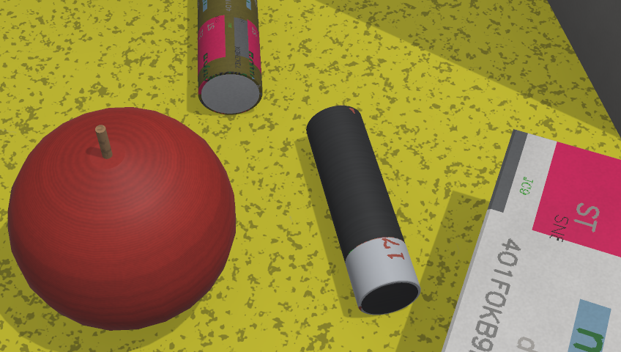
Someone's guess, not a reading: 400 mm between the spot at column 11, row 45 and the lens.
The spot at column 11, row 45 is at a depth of 332 mm.
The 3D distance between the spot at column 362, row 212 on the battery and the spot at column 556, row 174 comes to 55 mm.
